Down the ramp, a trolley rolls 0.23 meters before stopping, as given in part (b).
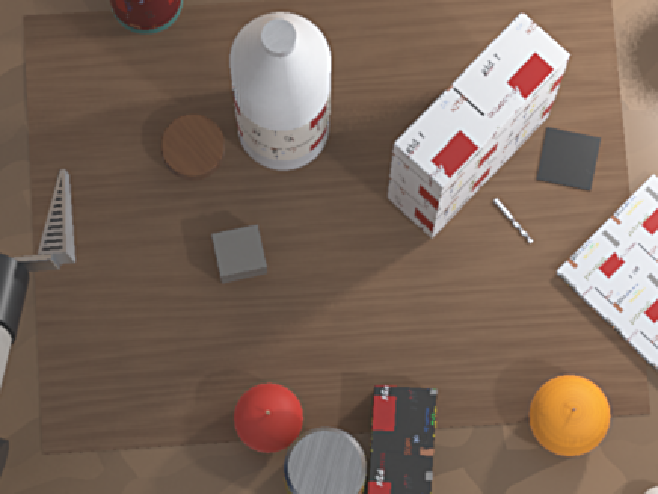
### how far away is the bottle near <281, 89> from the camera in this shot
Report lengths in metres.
About 2.23 meters.

